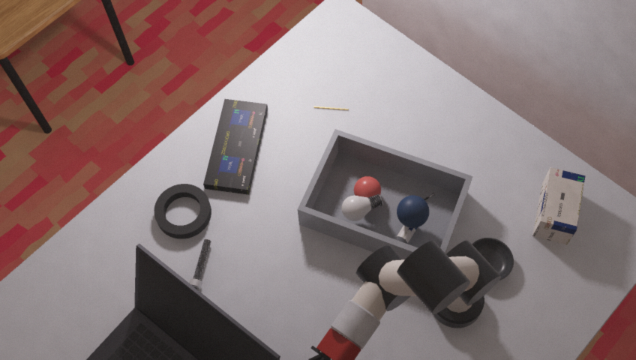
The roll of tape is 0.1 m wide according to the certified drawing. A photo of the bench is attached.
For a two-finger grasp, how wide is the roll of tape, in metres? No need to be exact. The true width of the roll of tape is 0.1 m.
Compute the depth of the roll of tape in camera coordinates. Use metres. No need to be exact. The camera is separated from the roll of tape by 1.5 m.
